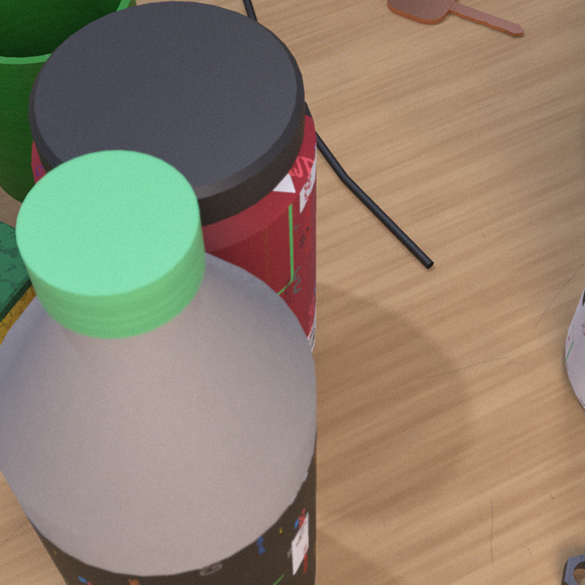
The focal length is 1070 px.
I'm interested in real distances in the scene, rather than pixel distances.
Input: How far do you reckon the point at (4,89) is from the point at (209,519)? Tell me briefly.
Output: Estimated: 8.1 inches.
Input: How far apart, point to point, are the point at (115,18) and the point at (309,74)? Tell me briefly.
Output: roughly 6.7 inches
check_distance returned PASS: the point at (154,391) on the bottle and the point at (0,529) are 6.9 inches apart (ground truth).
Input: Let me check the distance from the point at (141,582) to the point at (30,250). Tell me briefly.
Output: 3.3 inches
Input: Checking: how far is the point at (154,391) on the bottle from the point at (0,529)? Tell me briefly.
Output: 6.9 inches, going by the figure you gave.
